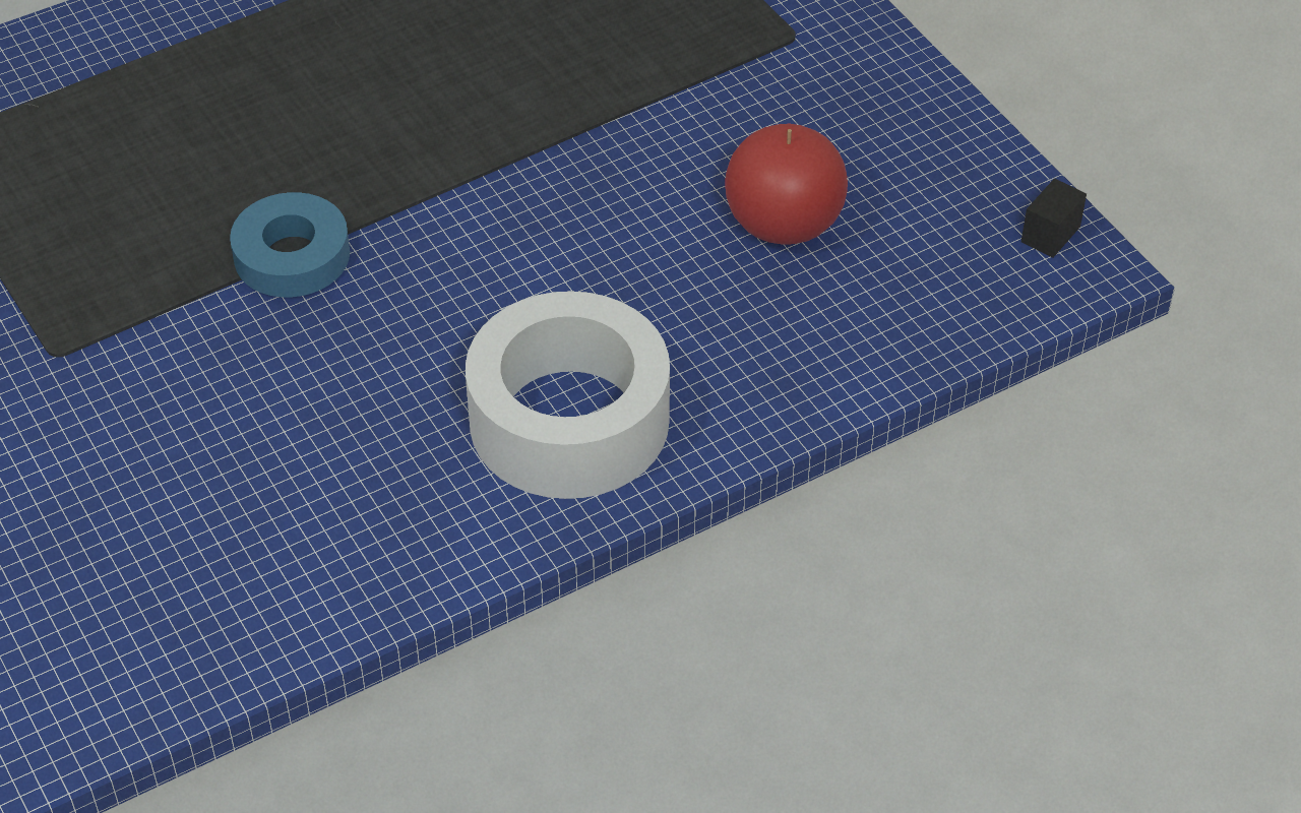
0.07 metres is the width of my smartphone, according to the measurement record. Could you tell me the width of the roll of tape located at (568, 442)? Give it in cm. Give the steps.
Depth ≈ 137.8 cm
Edge pixels: (468, 395), (669, 395)
Apparent size = 669 - 468 = 201 px
Focal length ≈ 2460 px
True size = depth × apparent size / focal length = 137.8 × 201 / 2460 = 11.3 cm
